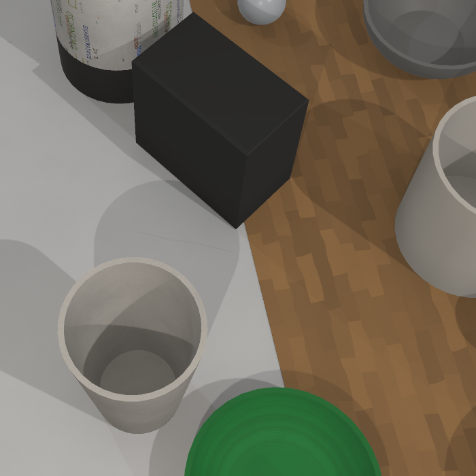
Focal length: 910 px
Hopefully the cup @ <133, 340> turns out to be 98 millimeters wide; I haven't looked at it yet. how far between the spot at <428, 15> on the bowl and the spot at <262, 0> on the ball 127 millimeters
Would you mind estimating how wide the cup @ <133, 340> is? 71 millimeters
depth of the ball 636 millimeters
